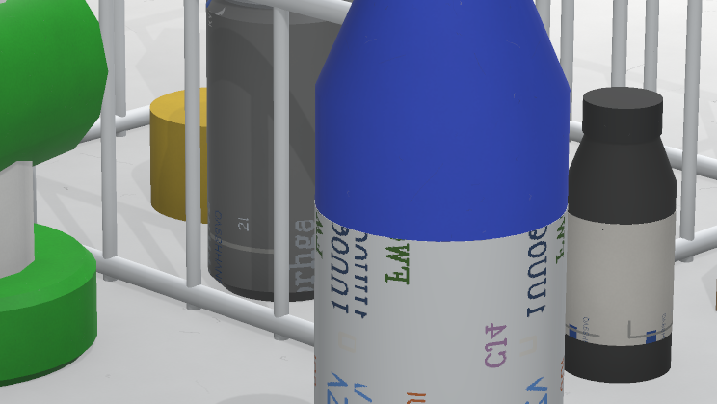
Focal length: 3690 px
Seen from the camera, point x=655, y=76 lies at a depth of 165 cm.
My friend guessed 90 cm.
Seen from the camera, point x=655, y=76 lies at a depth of 165 cm.
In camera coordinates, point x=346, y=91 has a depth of 108 cm.
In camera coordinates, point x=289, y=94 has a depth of 145 cm.
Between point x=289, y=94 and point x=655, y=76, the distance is 26 cm.
